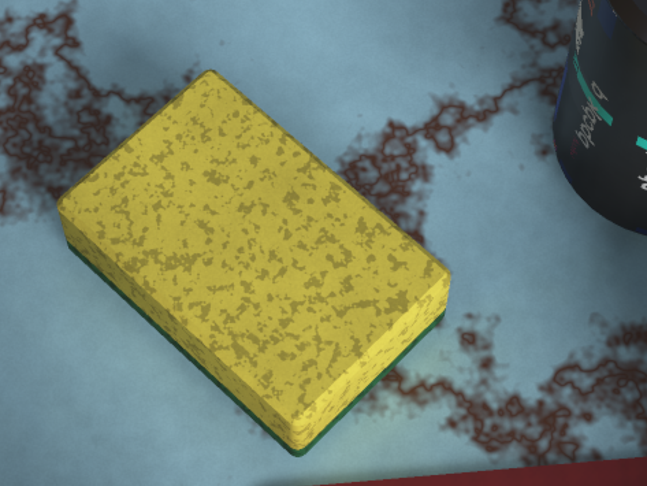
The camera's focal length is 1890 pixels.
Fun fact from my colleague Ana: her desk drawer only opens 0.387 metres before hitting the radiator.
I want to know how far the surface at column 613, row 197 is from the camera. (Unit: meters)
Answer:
0.583
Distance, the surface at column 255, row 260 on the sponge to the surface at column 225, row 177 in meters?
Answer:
0.029
